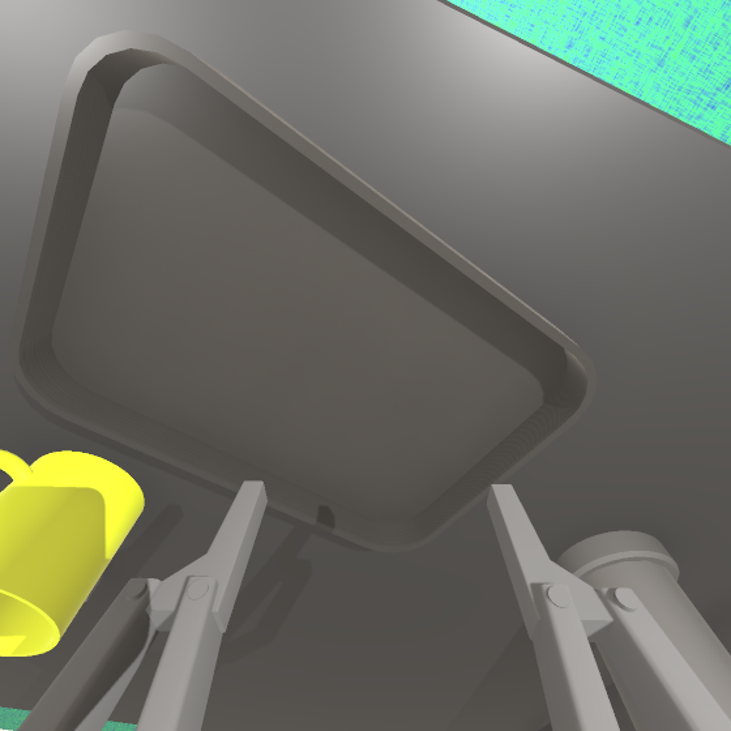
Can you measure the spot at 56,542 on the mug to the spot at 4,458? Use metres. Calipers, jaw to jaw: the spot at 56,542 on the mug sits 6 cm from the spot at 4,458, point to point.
0.06 meters

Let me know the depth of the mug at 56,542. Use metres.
approximately 0.193 meters

